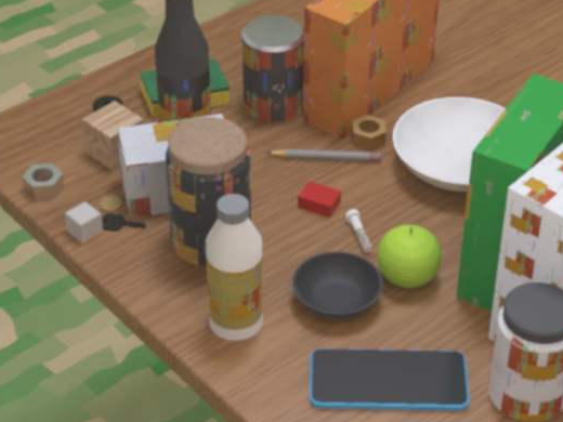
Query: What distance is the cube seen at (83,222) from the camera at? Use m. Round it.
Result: 1.6
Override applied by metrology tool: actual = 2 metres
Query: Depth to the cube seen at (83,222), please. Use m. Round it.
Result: 2
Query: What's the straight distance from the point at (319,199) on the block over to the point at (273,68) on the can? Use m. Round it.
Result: 0.2
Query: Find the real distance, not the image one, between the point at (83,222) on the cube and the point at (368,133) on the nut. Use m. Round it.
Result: 0.4
